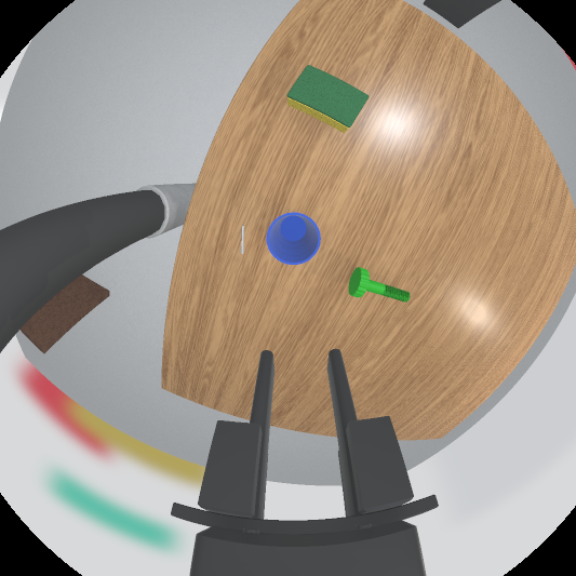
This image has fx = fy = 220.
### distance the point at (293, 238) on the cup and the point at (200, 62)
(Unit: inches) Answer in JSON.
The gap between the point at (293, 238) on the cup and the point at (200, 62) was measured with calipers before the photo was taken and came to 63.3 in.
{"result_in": 63.3}

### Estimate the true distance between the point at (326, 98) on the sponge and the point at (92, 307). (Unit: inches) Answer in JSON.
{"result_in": 82.9}

